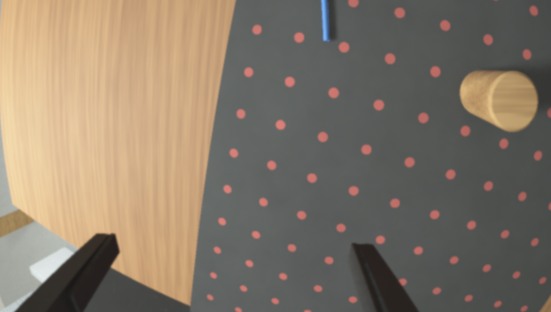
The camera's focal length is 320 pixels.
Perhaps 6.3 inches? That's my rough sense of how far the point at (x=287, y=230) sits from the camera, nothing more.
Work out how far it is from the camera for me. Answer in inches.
It's about 9.4 inches away.

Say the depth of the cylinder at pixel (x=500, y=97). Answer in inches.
The camera is 4.8 inches from the cylinder at pixel (x=500, y=97).

